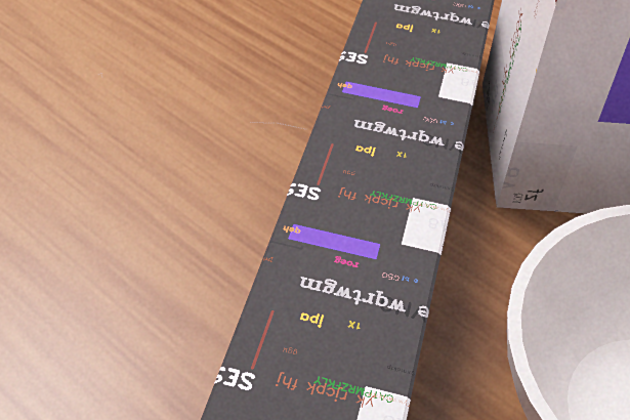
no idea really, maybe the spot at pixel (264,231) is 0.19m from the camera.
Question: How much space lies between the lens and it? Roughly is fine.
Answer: around 0.26m

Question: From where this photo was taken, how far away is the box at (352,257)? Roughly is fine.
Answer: around 0.21m

